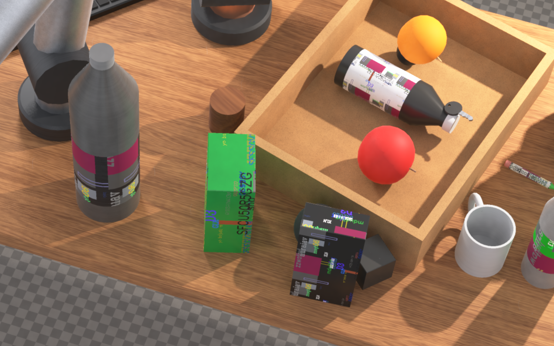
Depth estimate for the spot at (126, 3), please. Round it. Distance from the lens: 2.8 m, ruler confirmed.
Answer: 2.8 m
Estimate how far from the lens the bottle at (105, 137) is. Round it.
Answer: 2.3 m
